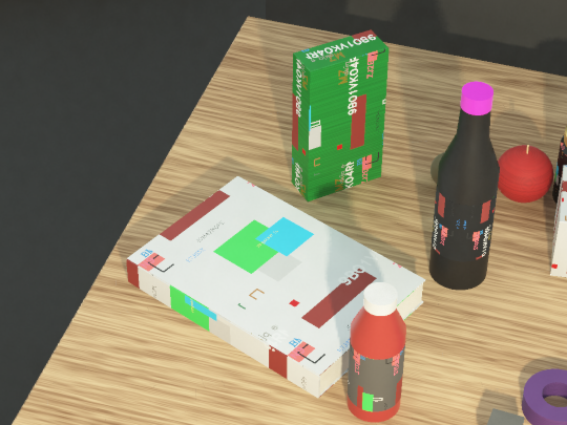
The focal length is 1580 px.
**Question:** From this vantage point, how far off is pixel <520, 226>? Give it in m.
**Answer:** 1.68 metres.

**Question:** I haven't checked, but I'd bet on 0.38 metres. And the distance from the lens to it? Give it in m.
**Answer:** 1.68 metres.

